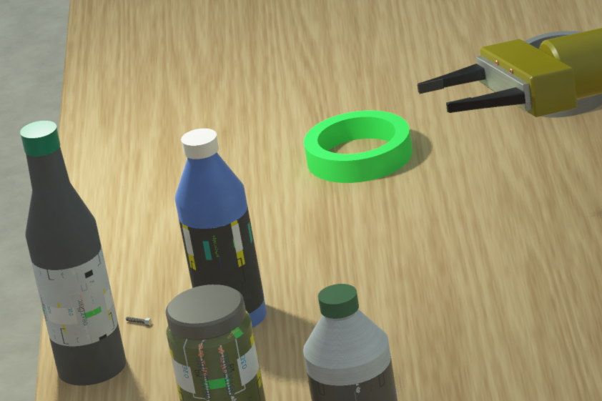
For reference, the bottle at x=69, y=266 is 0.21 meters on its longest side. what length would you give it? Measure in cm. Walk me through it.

Physical size ≈ 21.0 cm (your figure)
Answer: 21.0 cm
